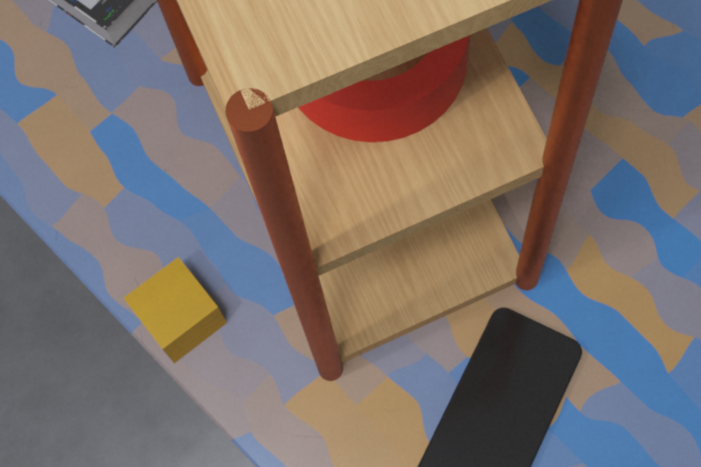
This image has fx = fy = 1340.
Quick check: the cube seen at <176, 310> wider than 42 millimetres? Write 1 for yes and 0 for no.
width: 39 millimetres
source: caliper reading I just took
0
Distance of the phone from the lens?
Roughly 795 millimetres
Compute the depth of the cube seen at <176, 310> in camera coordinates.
Roughly 780 millimetres
